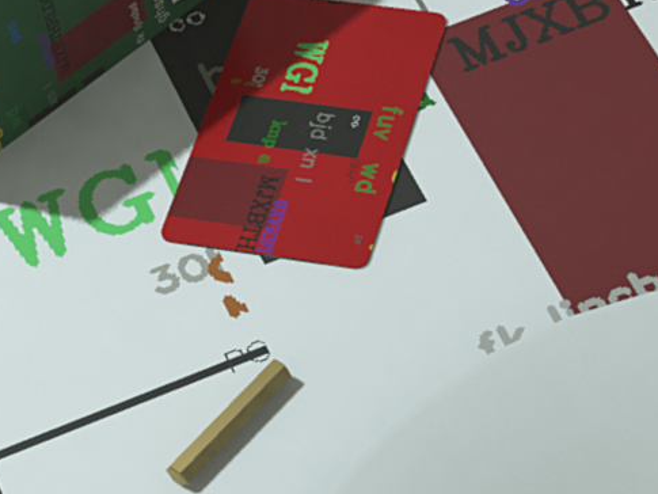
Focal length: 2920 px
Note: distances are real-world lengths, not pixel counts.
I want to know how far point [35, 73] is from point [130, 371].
0.089 m

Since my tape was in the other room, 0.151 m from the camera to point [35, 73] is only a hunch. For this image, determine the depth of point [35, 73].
0.748 m

